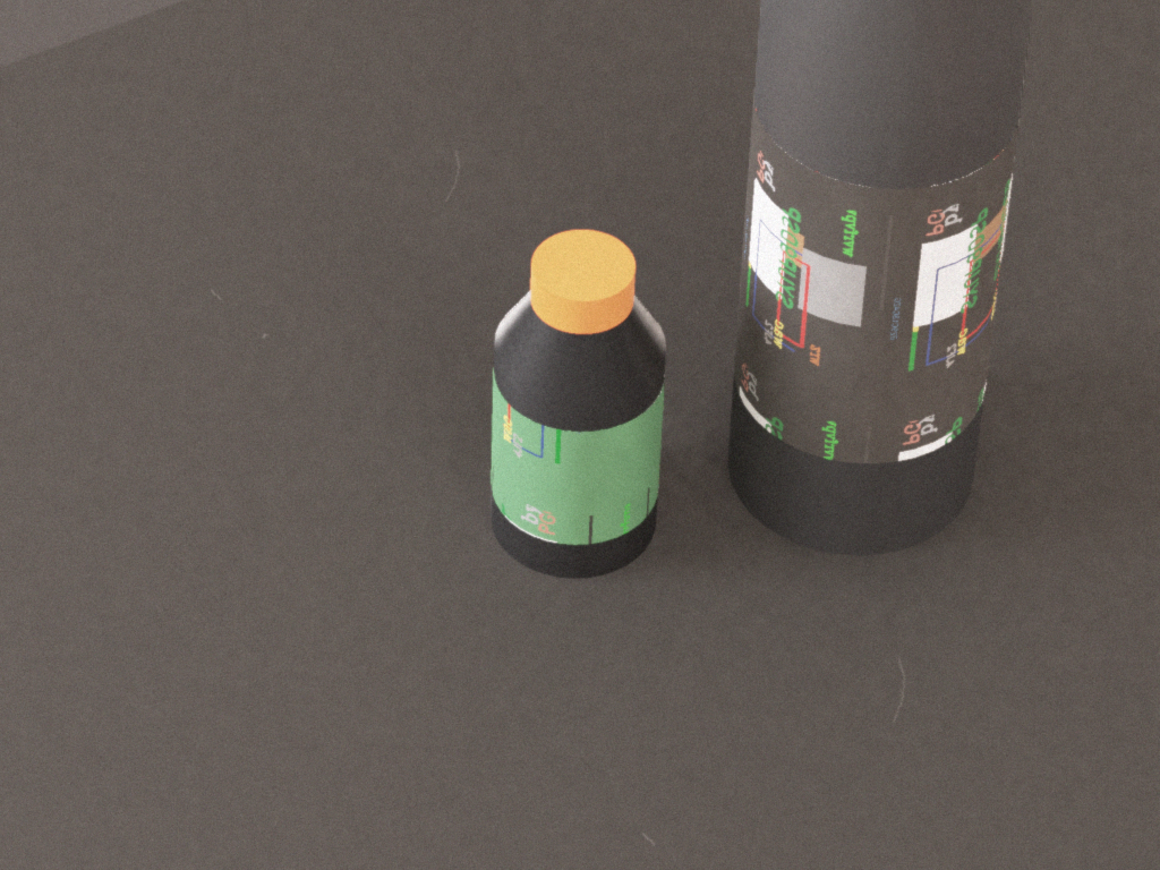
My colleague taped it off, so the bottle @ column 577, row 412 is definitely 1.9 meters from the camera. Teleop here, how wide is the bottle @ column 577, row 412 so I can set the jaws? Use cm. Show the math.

Distance from the camera ≈ 190.0 cm (given)
Opposite edges: (493, 401), (662, 407)
Span in pixels = √((662 − 493)² + (407 − 401)²) = 169 px
Focal length ≈ 4640 px
Actual span = distance from the camera × span in pixels / focal length = 190.0 × 169 / 4640 = 6.9 cm
